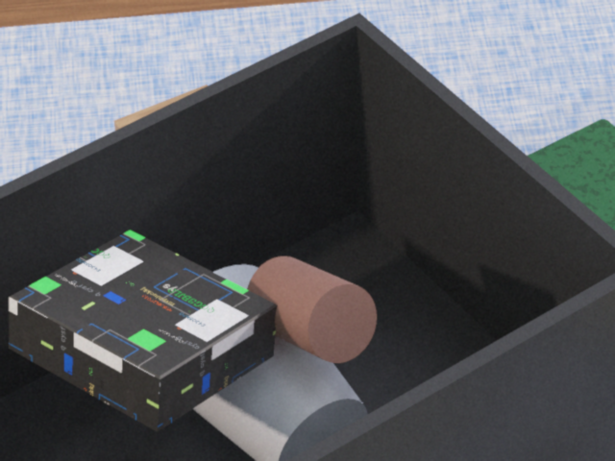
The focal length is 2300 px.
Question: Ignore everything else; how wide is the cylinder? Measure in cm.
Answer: 3.2 cm.

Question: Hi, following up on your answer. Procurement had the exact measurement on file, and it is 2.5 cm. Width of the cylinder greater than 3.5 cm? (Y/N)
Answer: N.

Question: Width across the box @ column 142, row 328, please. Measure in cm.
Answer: 6.9 cm.

